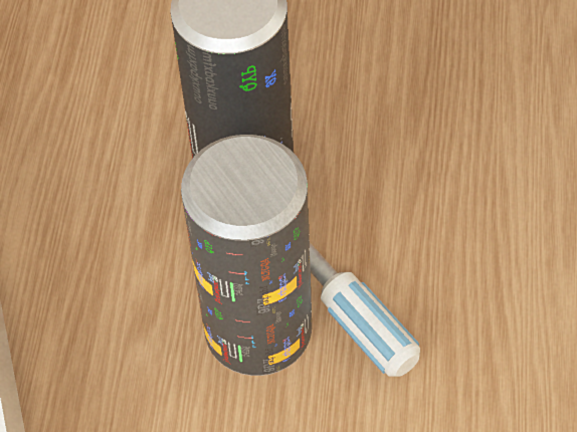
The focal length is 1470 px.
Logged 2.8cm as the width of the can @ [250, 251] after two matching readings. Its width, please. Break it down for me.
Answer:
True size = 2.8 cm, as given
There's nothing to calculate: the width is 2.8 cm.
